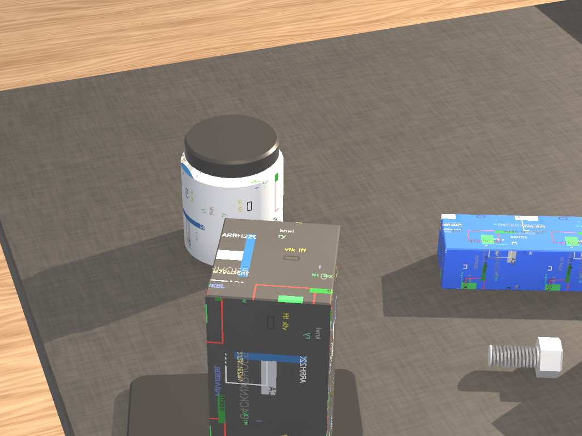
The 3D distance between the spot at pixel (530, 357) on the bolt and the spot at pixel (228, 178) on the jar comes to 25.5 cm.
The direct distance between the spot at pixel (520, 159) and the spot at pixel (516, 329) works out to 24.1 cm.
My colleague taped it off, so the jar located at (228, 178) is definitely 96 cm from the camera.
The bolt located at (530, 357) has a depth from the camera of 90.2 cm.
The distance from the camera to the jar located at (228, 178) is 96 cm.
